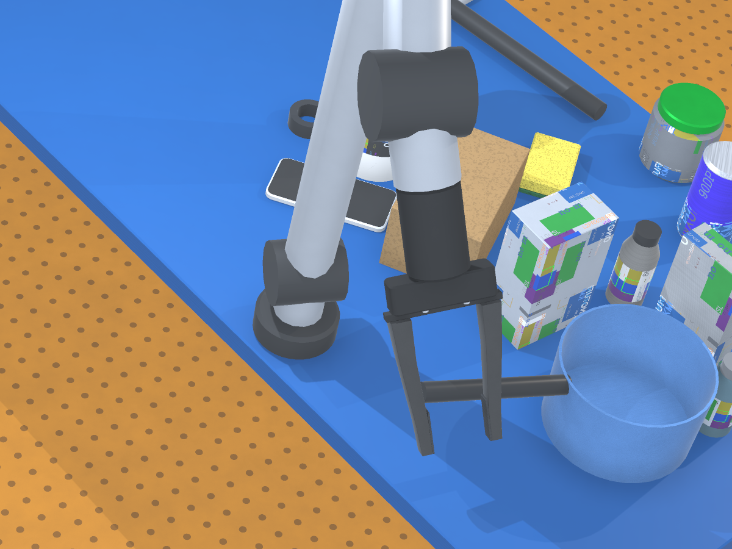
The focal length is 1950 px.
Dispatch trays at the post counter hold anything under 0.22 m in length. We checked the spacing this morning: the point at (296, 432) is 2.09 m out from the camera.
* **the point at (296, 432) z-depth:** 2.09 m
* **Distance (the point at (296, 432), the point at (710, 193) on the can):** 0.61 m
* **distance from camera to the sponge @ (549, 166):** 1.73 m
